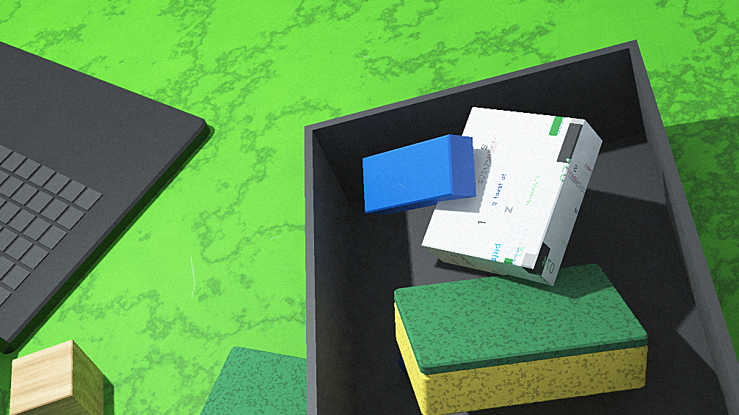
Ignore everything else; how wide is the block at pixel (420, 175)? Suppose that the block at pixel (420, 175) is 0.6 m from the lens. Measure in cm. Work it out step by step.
Depth = 60.0 cm (from the question)
Endpoints: (412, 145), (425, 206)
Apparent span = √((425 − 412)² + (206 − 145)²) = 62 px
Focal length ≈ 1120 px
Real span = depth × apparent span / focal length = 60.0 × 62 / 1120 = 3.3 cm
